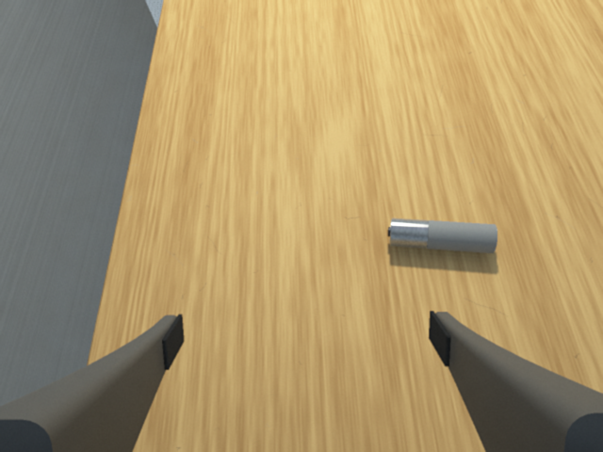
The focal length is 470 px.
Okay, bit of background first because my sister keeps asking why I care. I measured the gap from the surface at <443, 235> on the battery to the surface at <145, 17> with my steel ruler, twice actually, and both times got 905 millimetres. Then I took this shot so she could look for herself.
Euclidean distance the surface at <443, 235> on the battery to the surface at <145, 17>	905 millimetres
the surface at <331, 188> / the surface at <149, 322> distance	89 millimetres
